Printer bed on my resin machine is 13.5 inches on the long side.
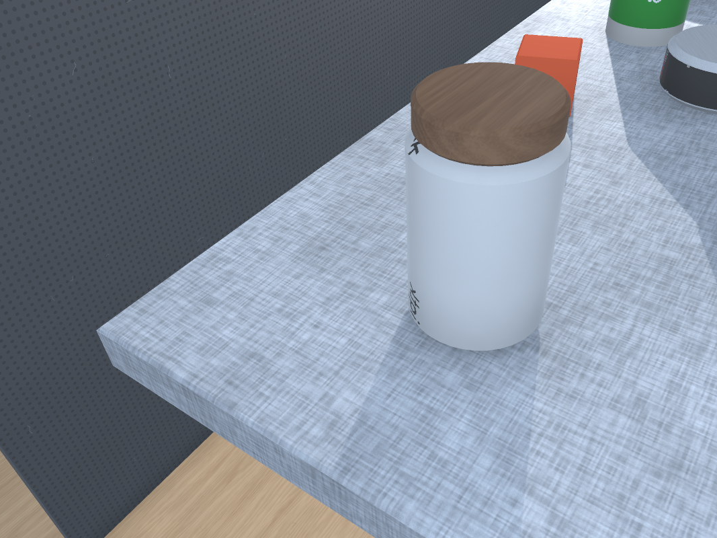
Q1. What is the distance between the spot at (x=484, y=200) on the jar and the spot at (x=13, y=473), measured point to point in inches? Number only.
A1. 40.6

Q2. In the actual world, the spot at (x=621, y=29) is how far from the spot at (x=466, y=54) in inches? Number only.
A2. 31.2

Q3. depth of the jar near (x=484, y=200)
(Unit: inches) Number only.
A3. 9.2

